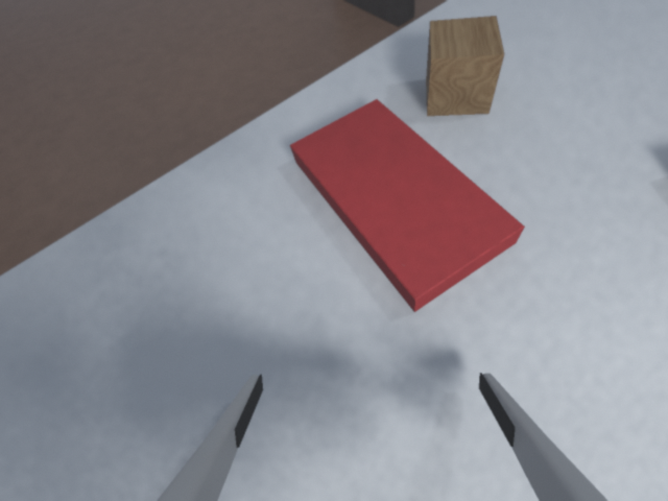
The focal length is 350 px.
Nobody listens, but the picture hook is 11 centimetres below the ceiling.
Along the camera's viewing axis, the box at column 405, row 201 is 21.8 centimetres out.
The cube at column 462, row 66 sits 24.2 centimetres from the camera.
